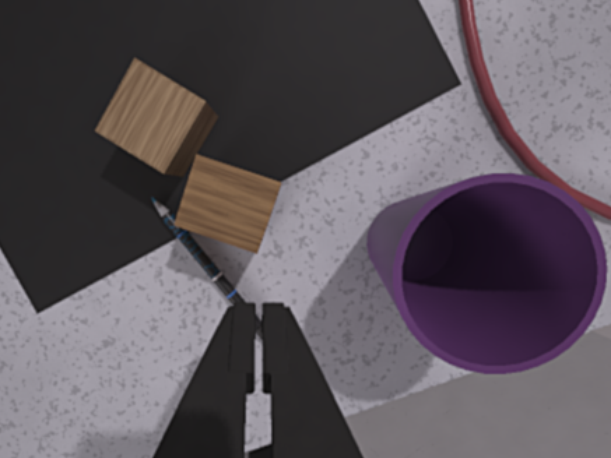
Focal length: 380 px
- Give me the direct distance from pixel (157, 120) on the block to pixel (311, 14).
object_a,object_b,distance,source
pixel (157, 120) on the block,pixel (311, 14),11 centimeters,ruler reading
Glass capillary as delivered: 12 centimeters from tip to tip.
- 11 centimeters
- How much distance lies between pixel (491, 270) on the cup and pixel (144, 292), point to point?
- approx. 19 centimeters
